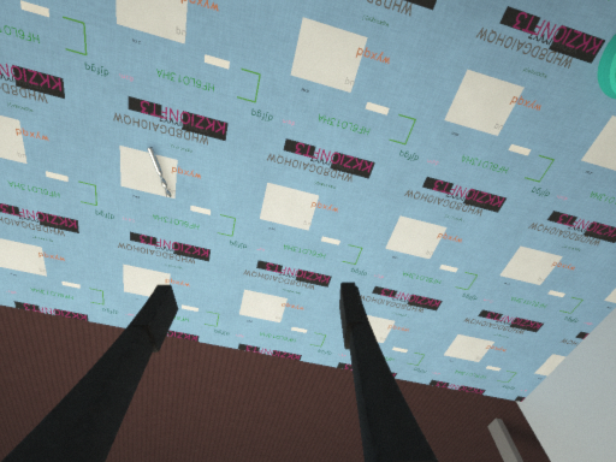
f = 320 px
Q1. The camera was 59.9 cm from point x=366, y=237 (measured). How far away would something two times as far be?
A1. It works out to 119.8 cm.

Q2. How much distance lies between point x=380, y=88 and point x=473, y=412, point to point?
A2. I get 312.9 cm.

